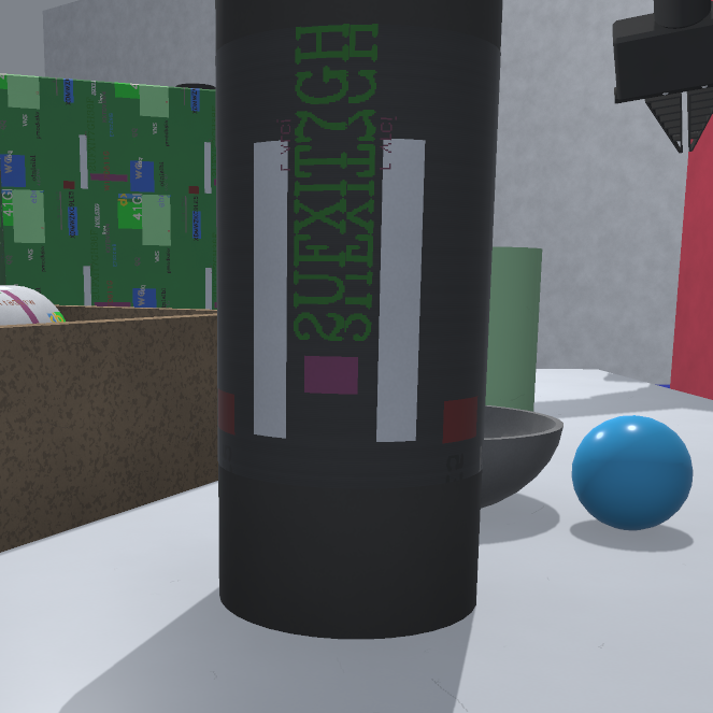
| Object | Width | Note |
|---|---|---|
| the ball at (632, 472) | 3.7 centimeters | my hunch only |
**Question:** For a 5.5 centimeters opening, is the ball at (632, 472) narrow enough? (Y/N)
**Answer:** Y

